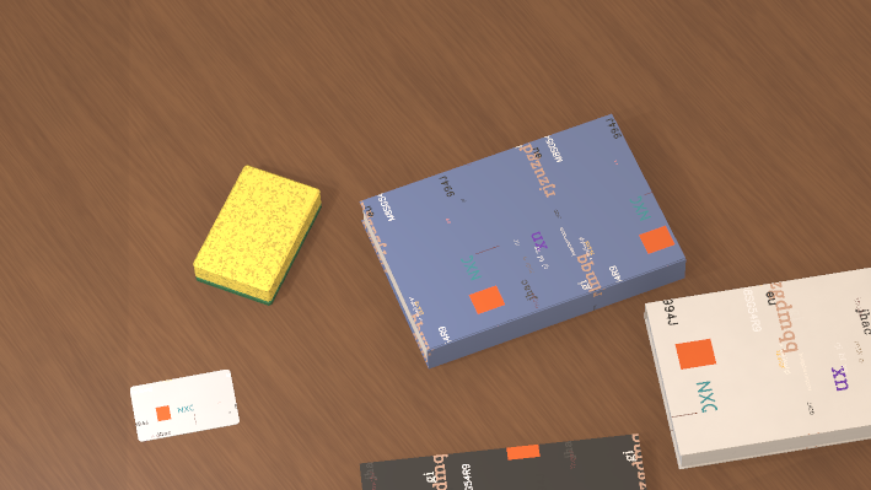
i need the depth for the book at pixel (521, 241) 2.74 m
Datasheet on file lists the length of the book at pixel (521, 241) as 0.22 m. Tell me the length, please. 0.22 m
